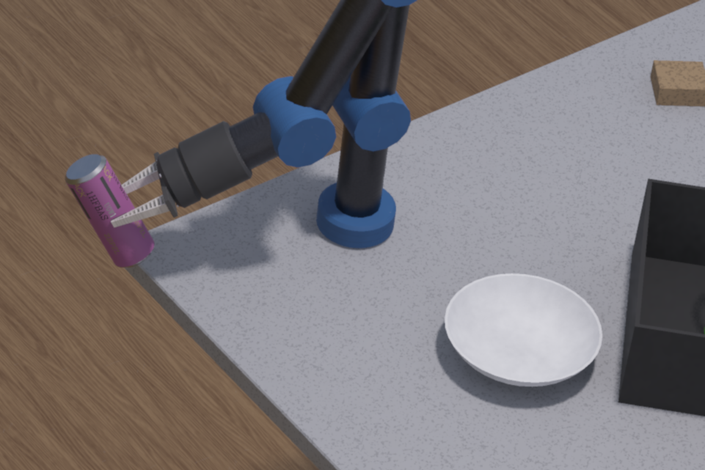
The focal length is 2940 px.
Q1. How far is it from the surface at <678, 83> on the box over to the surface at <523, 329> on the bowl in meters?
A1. Around 0.5 meters

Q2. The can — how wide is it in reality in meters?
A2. Around 0.05 meters

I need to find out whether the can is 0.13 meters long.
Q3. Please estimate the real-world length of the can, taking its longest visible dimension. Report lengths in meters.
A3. Around 0.14 meters

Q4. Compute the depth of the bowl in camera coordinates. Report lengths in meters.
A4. Around 3.43 meters

